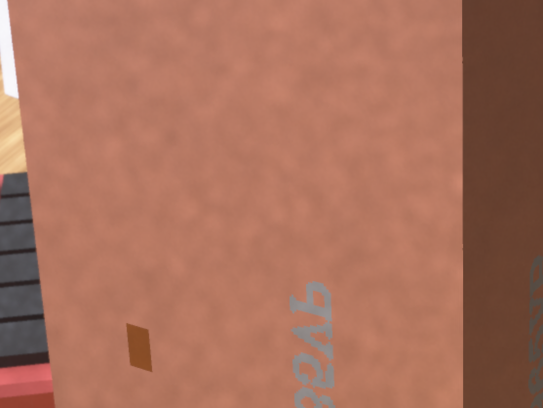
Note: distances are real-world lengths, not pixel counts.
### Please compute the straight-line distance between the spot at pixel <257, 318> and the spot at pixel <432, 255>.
Around 1.2 in, point to point.

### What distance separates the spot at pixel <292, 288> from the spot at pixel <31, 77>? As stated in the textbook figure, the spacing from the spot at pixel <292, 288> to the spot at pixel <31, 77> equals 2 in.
No need to estimate: it's 2 in.

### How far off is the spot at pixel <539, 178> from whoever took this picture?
8 in from the camera.

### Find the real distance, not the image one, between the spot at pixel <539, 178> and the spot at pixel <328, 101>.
I get 1.3 in.

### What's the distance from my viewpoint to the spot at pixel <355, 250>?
It's 7.8 in away.

